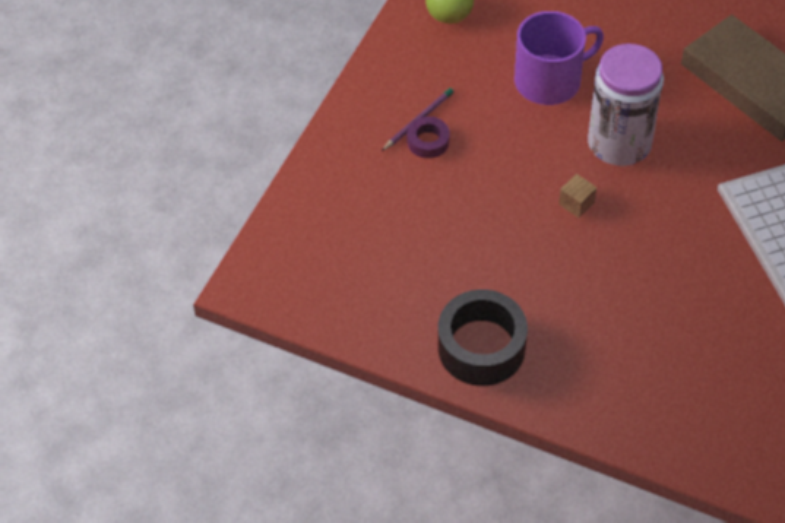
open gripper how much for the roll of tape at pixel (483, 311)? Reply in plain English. 0.1 m or so.
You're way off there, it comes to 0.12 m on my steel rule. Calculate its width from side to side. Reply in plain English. 0.12 m
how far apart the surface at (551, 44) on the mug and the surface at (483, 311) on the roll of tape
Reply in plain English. It comes to 0.53 m.
